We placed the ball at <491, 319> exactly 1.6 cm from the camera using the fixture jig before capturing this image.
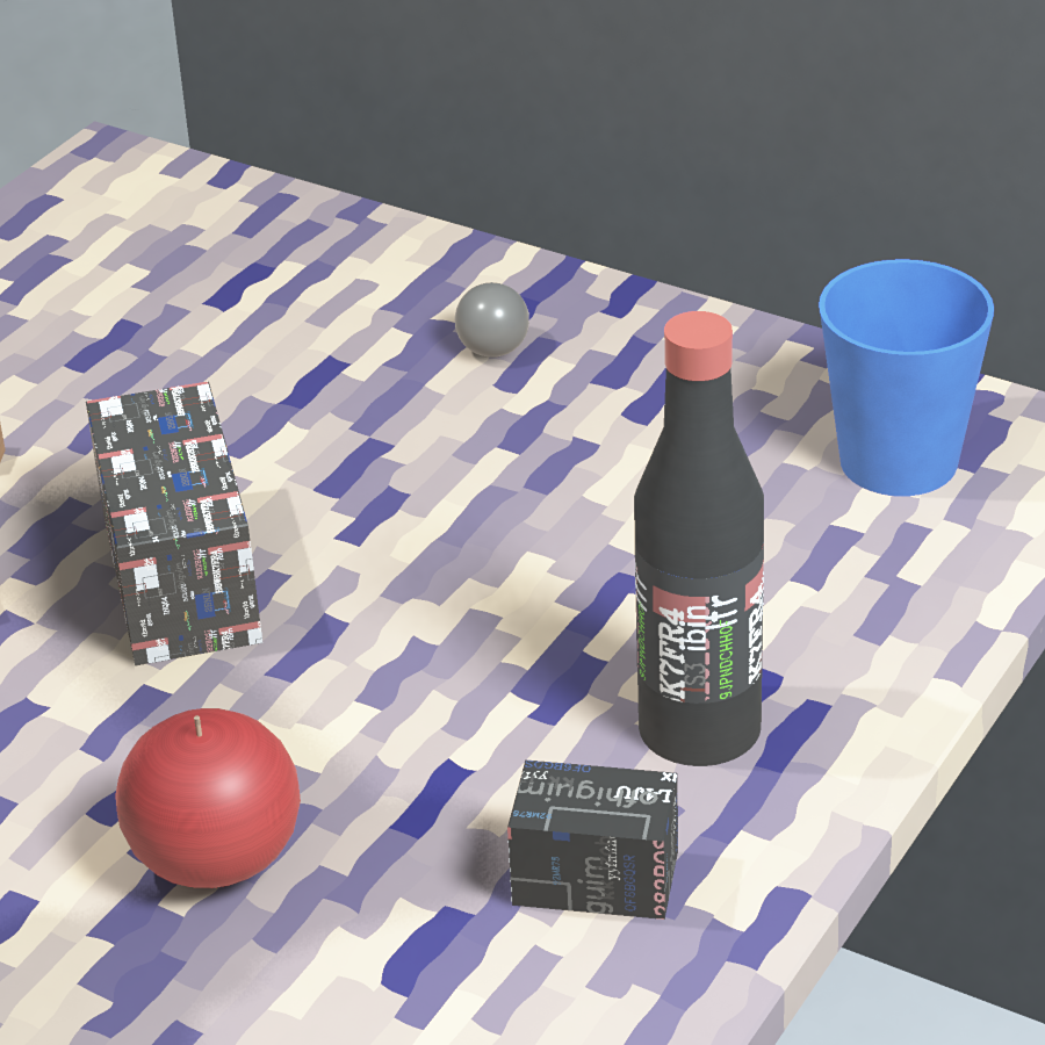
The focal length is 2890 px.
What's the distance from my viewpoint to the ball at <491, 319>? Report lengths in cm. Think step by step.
1.6 cm can't be right, so I'll go by the picture.
Physical size ≈ 4.2 cm
Edge pixels: (455, 319), (528, 319)
Apparent size = 528 - 455 = 73 px
Depth = focal length × physical size / apparent size = 2890 × 4.2 / 73 = 166.3 cm
